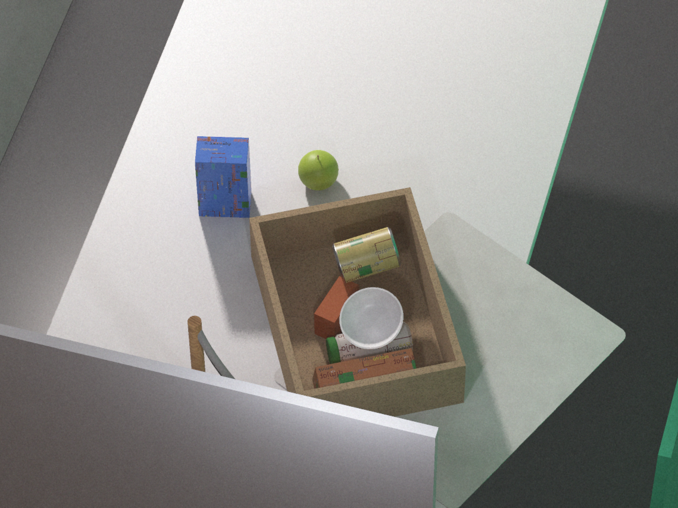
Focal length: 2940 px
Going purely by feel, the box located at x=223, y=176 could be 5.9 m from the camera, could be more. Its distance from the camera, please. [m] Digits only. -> 5.36
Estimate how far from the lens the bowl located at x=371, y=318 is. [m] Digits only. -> 5.23
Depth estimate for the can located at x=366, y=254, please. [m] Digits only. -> 5.23
